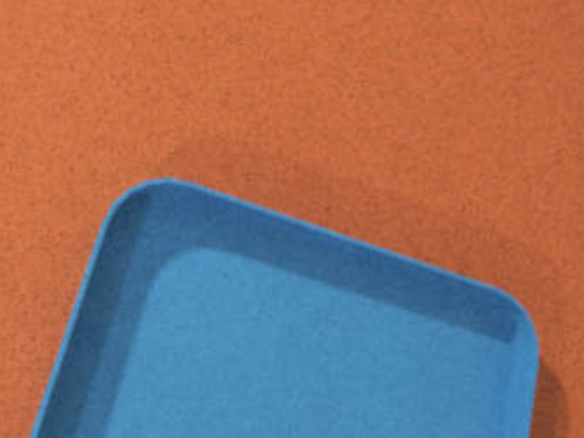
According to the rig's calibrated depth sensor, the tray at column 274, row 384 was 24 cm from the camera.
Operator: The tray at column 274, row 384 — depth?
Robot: 24 cm.
